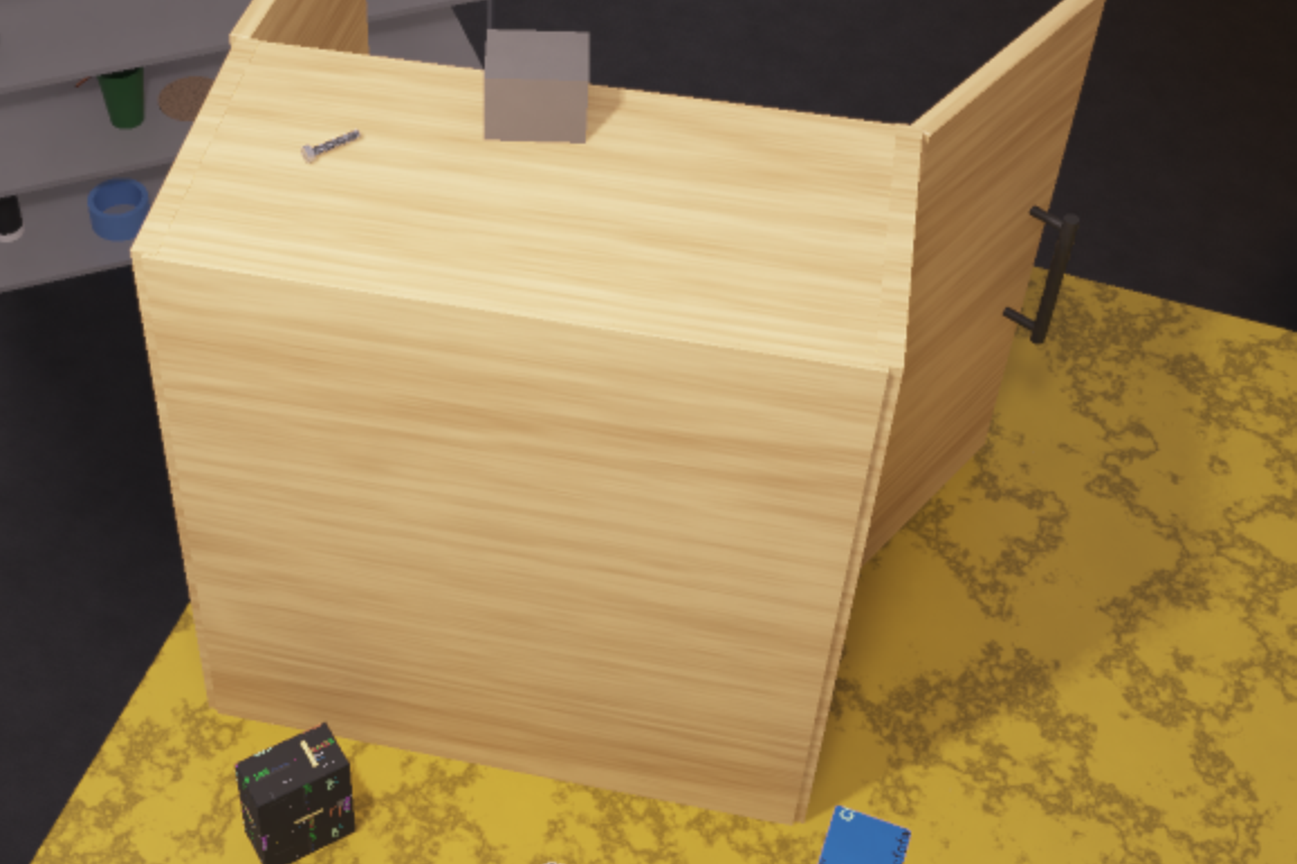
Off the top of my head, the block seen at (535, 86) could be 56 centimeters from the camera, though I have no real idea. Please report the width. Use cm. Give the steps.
Distance from the camera ≈ 115.4 cm
Edges: (483, 84), (586, 87)
Size in pixels = √((586 - 483)² + (87 - 84)²) = 103 px
Focal length ≈ 1940 px
Real size = distance from the camera · size in pixels / focal length = 115.4 · 103 / 1940 = 6.1 cm
